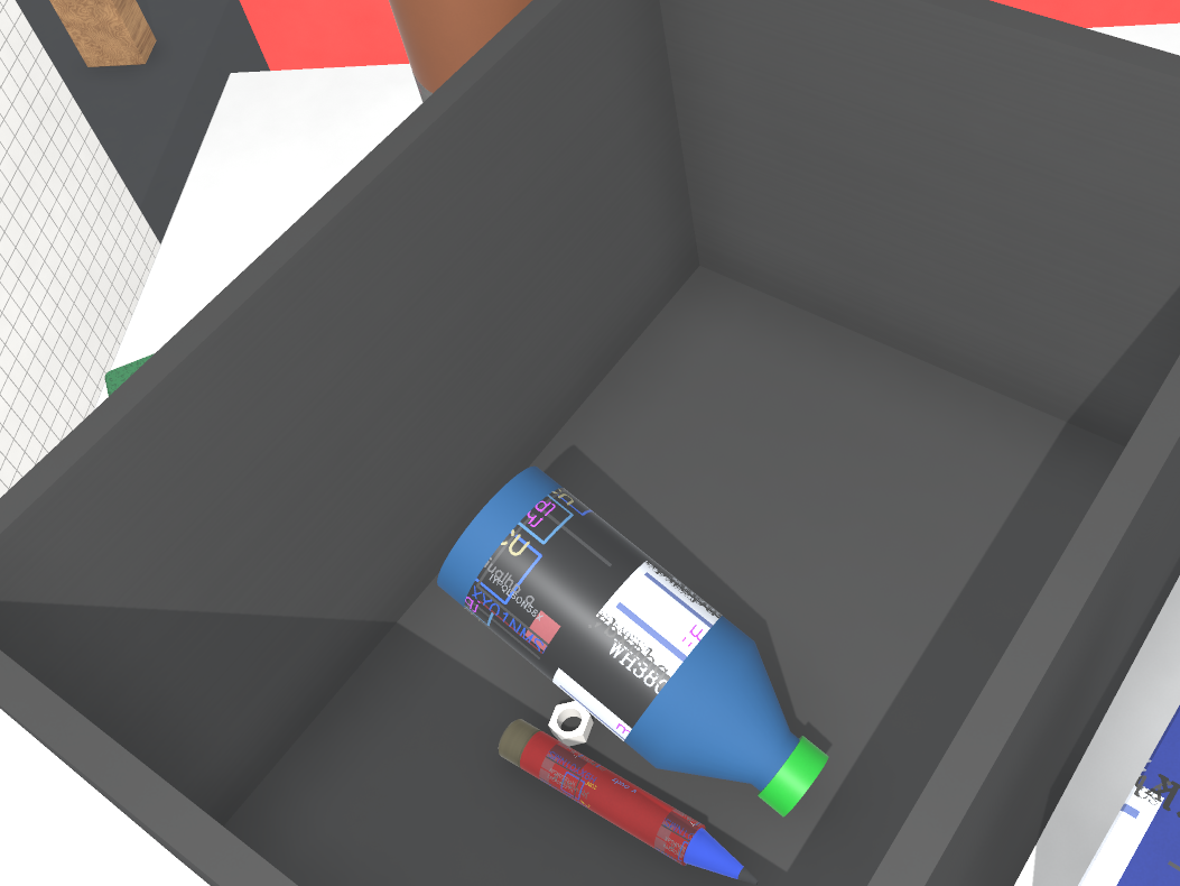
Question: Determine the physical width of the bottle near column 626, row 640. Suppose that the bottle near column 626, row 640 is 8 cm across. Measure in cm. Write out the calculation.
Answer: Actual size = 8.0 cm (given)
No estimate is needed, so the answer is 8.0 cm.
